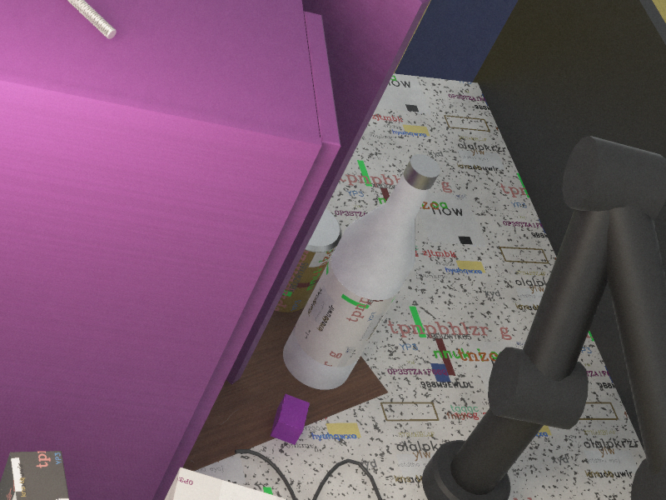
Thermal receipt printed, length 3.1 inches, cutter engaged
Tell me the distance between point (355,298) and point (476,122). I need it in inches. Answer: approximately 23.3 inches
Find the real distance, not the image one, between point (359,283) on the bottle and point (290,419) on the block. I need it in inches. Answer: approximately 6.2 inches
